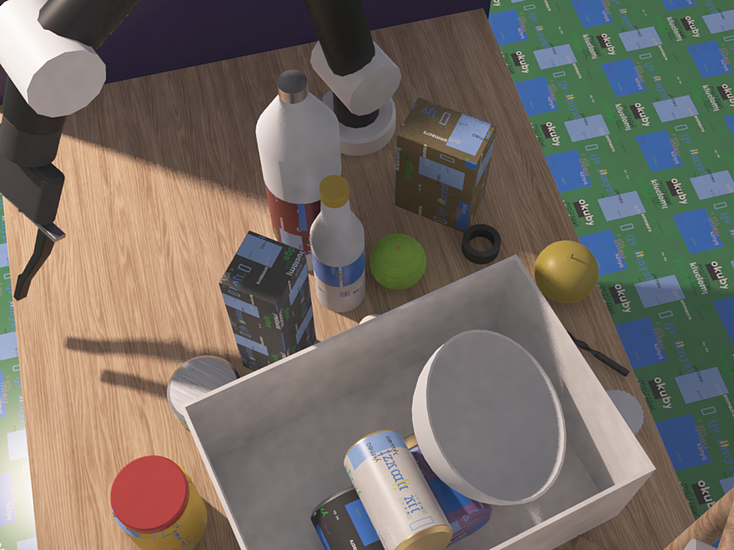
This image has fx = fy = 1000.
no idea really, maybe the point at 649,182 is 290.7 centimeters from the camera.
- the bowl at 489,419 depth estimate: 107.1 centimeters
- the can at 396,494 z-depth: 95.1 centimeters
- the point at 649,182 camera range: 230.2 centimeters
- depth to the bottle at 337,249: 107.9 centimeters
